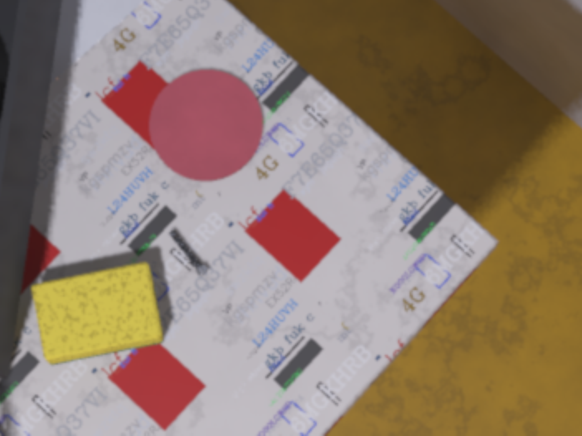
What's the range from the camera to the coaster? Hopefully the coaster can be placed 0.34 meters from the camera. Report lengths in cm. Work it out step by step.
Real span ≈ 8.8 cm
Endpoints: (150, 125), (262, 125)
Span in pixels = 262 − 150 = 112 px
Focal length ≈ 2500 px
Depth = focal length × real span / span in pixels = 2500 × 8.8 / 112 = 196.4 cm
